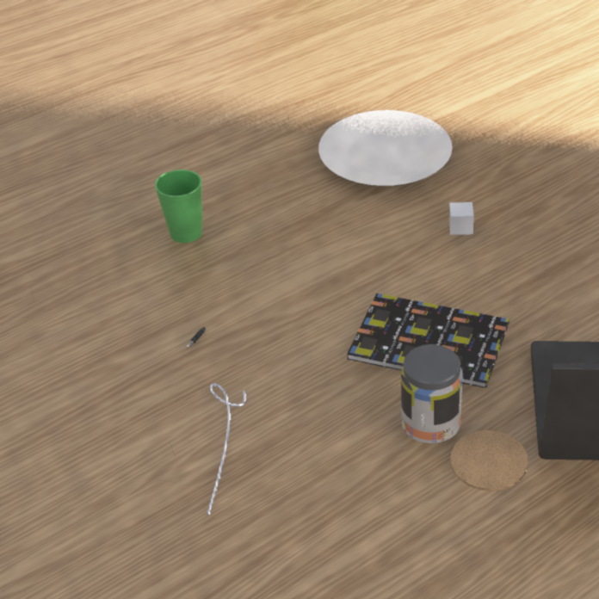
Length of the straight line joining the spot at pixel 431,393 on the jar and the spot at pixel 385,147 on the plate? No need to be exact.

That's roughly 0.7 meters.

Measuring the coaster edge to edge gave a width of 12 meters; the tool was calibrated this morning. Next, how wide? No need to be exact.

I think there's been a mix-up: it looks like 0.1 meters, not 12 meters.

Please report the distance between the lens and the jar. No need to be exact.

That's 1.5 meters.

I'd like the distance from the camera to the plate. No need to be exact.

Depth: 2.1 meters.

